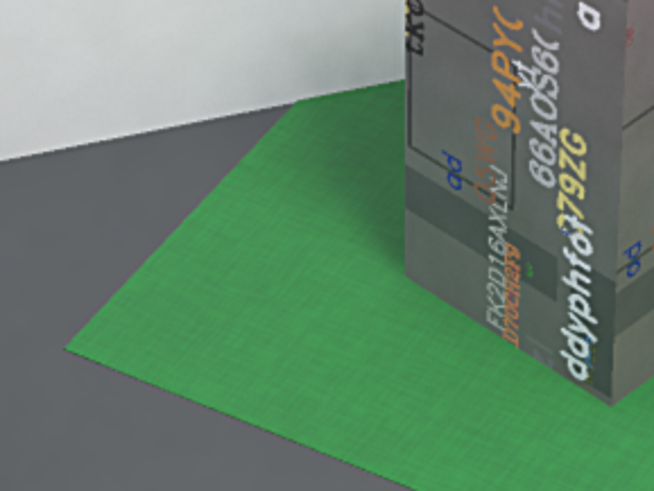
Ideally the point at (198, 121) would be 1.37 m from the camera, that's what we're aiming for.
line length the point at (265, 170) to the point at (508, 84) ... 0.16 m
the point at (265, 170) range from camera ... 1.52 m
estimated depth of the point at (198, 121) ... 1.54 m
